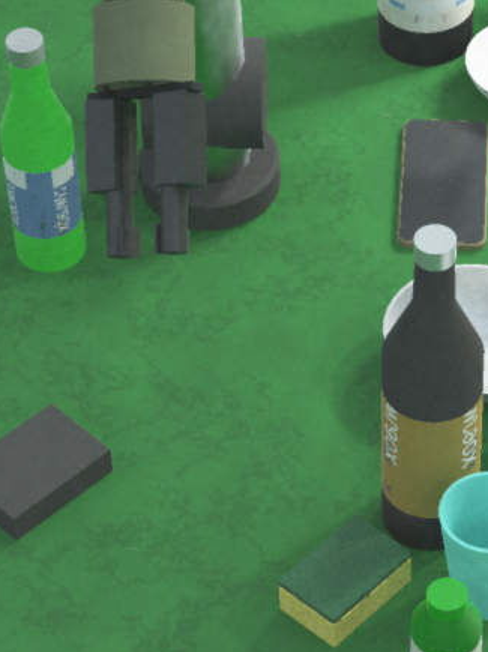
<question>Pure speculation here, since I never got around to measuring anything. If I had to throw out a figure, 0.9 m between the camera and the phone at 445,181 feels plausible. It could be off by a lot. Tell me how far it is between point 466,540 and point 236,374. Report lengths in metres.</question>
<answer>Just about 0.3 m.</answer>
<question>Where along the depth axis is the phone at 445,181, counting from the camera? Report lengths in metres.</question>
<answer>The camera is 2.4 m from the phone at 445,181.</answer>
